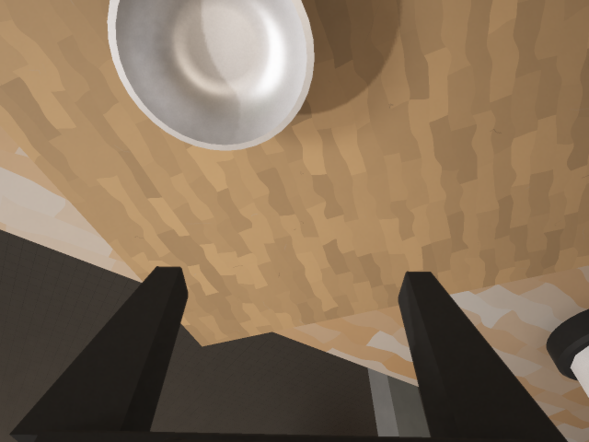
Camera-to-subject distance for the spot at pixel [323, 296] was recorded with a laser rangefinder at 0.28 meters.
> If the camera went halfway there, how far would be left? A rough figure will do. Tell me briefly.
That would be 0.14 meters.
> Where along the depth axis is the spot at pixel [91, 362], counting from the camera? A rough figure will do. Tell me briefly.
0.08 meters.
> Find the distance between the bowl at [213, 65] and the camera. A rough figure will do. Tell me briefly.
0.17 meters.
